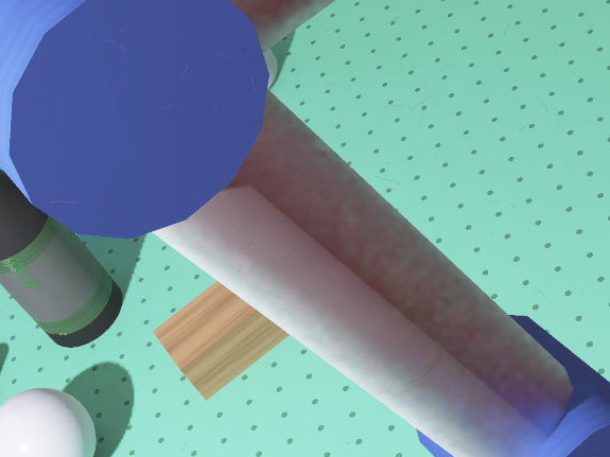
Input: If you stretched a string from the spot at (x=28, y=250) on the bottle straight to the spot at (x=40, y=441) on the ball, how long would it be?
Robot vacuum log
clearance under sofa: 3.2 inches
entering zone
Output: Straight line: 5.1 inches.
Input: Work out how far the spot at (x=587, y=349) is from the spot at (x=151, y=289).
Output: Just about 12.8 inches.
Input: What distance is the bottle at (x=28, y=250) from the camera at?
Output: Somewhere near 36.1 inches.
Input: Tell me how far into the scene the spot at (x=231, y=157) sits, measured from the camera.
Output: Close to 15.7 inches.
